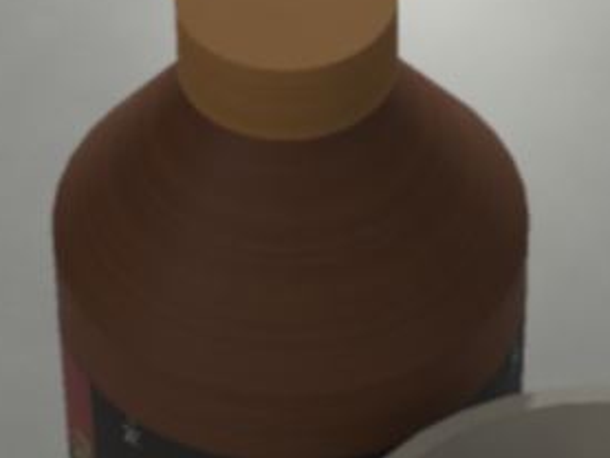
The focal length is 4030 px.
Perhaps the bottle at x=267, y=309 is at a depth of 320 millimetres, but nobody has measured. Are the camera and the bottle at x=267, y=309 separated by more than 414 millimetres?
Yes.

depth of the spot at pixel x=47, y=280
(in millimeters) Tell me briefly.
Maybe 695 millimetres.

